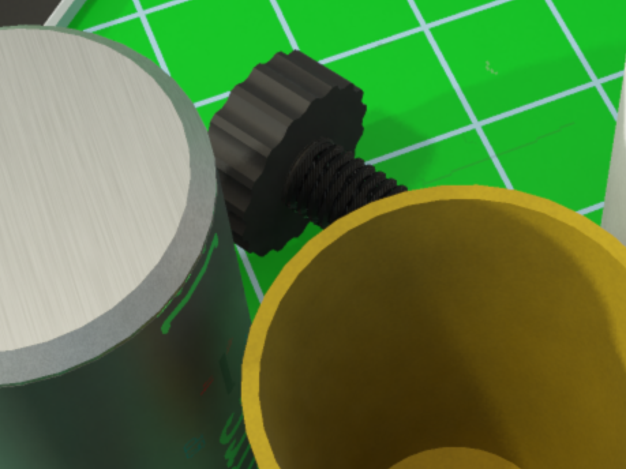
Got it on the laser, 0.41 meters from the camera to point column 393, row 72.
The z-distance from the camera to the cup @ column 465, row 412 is 0.337 meters.
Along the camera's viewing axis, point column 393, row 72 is 0.41 meters out.
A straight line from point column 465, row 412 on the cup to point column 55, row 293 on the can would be 0.117 meters long.
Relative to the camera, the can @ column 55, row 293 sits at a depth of 0.254 meters.
